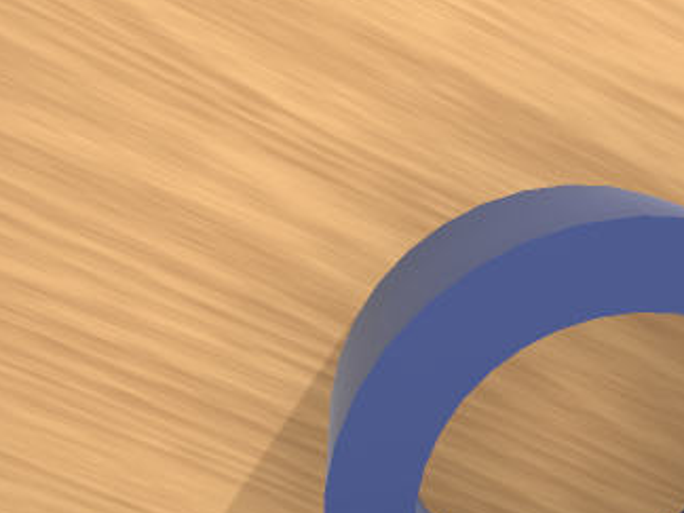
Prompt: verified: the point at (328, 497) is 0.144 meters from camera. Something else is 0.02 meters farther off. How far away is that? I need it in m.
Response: 0.164 meters

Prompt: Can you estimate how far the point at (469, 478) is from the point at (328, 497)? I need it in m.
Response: 0.061 meters

